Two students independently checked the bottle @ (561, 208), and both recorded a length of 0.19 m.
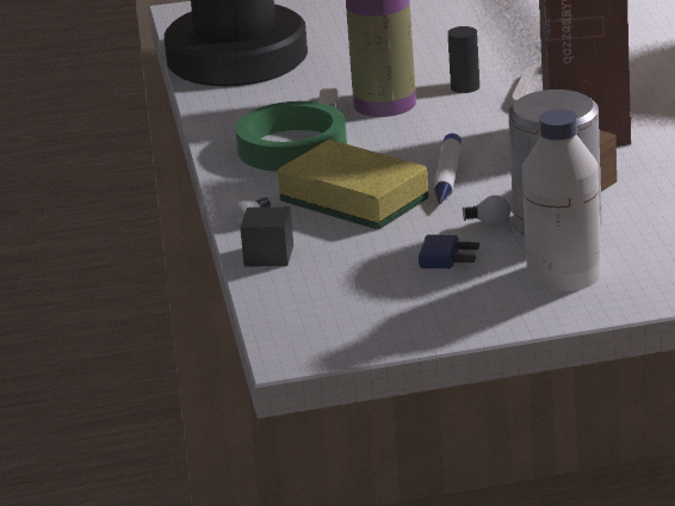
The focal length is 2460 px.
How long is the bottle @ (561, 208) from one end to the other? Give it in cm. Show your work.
Physical size = 19.0 cm (as stated)
No estimate is needed, so the answer is 19.0 cm.
